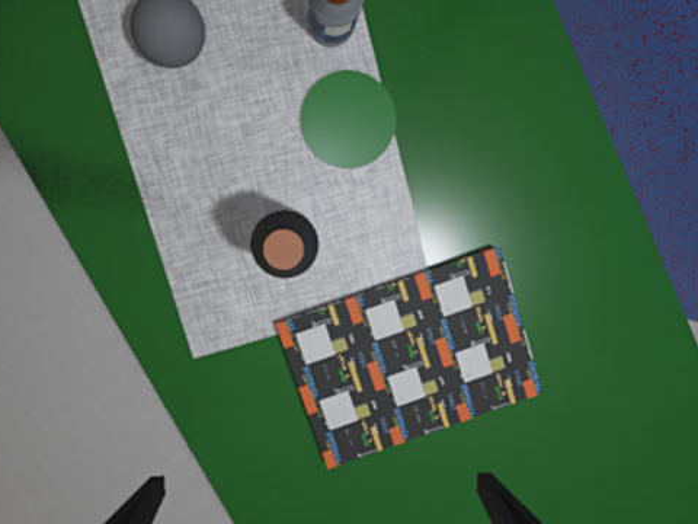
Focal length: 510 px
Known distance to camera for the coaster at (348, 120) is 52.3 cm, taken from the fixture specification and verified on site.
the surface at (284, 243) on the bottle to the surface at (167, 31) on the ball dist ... 22.3 cm.
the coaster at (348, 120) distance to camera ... 52.3 cm.
